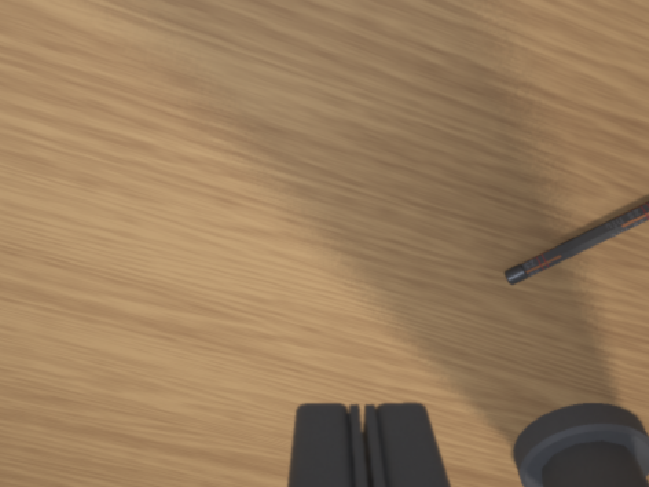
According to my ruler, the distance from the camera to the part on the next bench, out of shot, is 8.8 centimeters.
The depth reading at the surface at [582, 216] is 31 centimeters.
